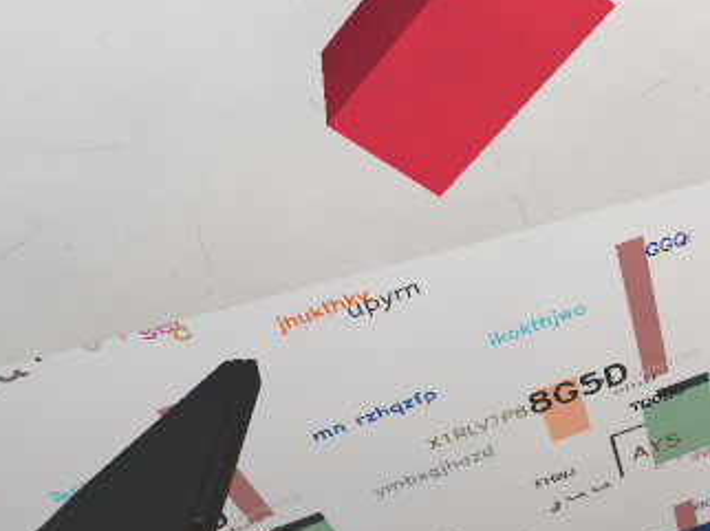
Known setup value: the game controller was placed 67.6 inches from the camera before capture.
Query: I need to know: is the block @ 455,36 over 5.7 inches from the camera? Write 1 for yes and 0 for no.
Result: 1
